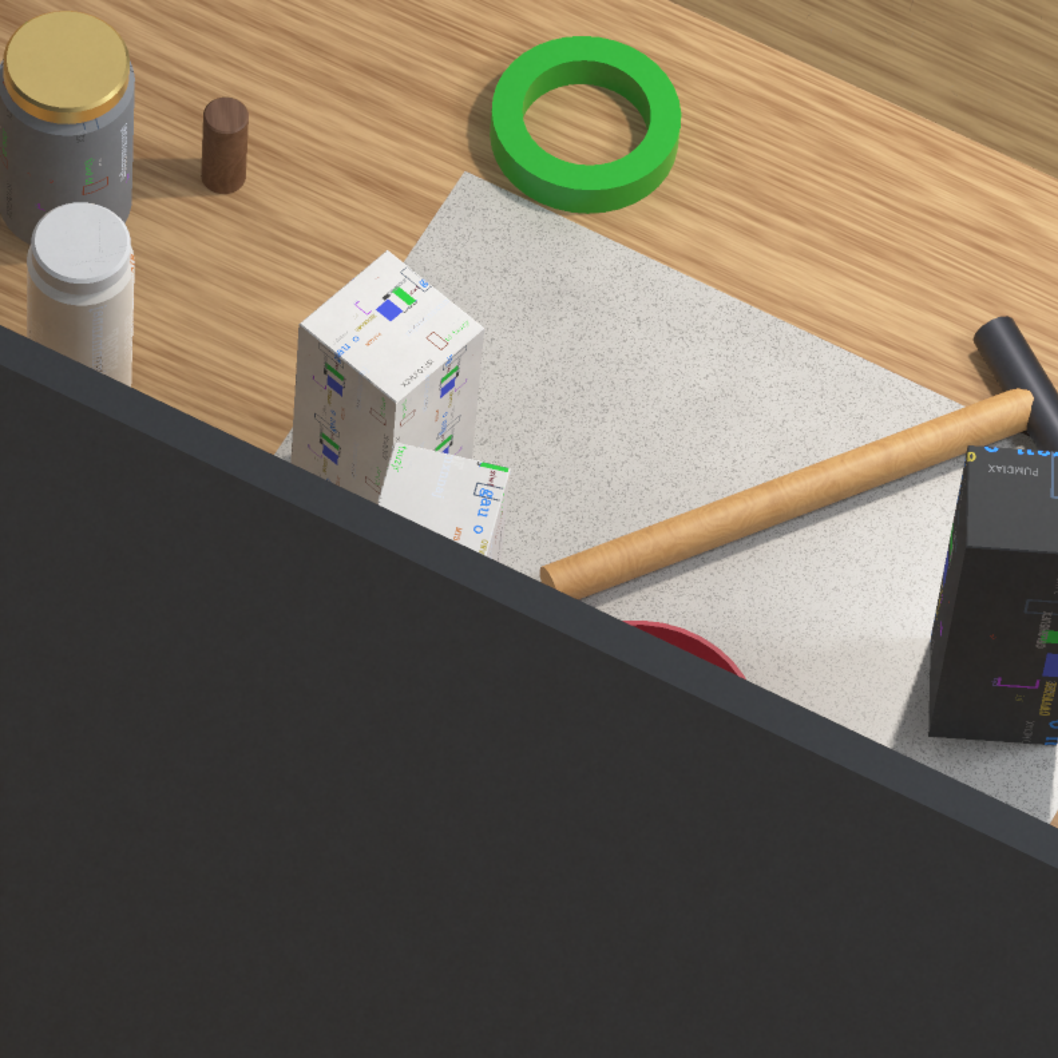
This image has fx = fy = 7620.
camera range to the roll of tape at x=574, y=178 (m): 4.5
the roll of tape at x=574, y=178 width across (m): 0.1
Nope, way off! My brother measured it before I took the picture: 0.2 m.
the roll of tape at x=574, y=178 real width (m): 0.2
